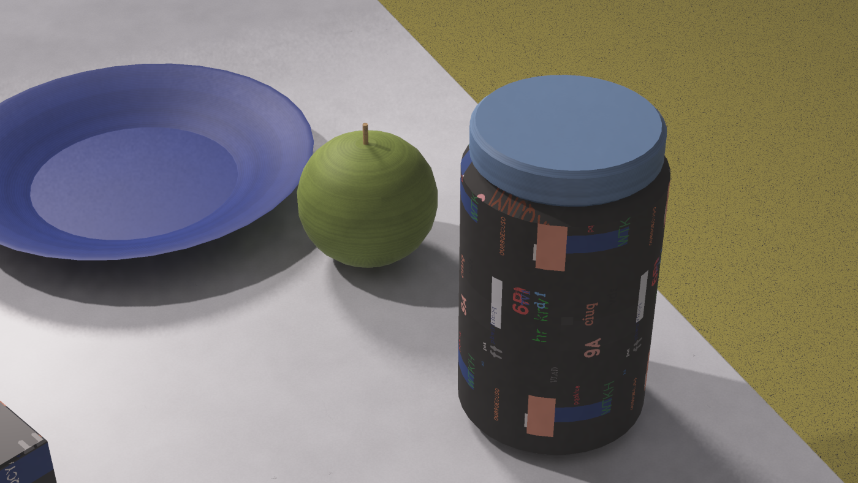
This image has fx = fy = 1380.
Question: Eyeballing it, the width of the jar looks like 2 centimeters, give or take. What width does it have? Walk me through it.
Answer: Depth ≈ 52.1 cm
Edge pixels: (459, 263), (659, 266)
Size in the image = sqrt((659 - 459)^2 + (266 - 263)^2) = 200 px
Actual size = depth * size in the image / focal length = 52.1 * 200 / 1380 = 7.6 cm
